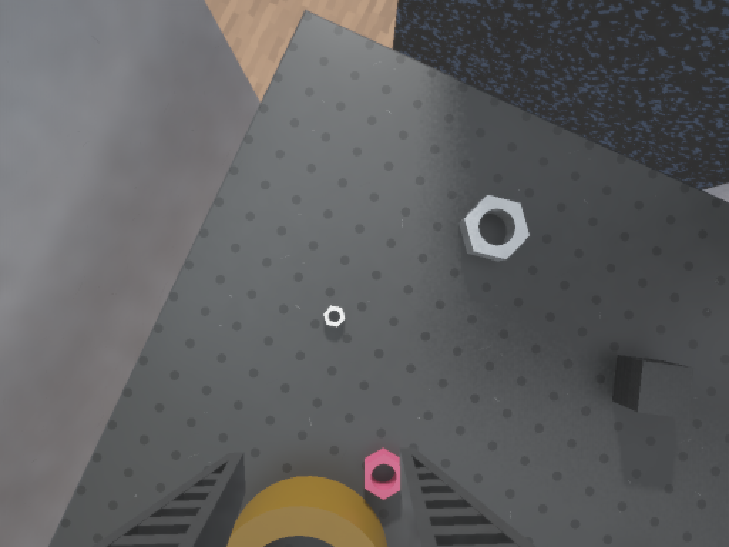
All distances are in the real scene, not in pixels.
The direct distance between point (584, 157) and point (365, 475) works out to 10.5 inches.
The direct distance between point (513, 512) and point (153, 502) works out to 9.7 inches.
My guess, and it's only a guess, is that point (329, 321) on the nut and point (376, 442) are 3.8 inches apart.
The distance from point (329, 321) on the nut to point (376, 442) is 3.5 inches.
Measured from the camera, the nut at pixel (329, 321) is 13.3 inches away.
